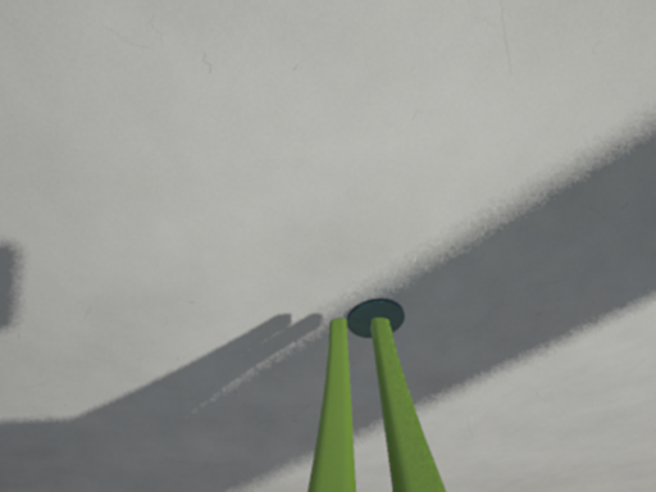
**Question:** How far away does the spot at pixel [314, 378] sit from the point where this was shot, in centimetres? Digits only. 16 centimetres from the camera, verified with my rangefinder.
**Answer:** 16

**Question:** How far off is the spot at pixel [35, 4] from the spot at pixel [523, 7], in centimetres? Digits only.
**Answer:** 9.9

